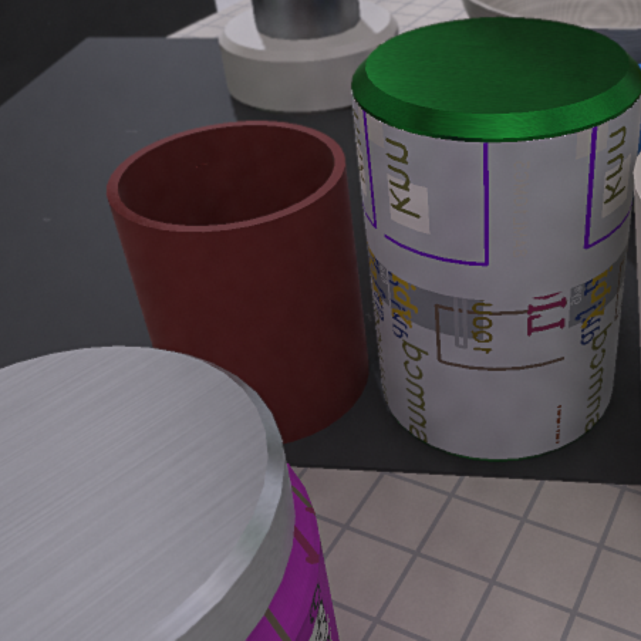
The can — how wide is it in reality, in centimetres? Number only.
6.9
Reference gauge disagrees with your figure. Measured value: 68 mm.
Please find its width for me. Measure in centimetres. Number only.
6.8
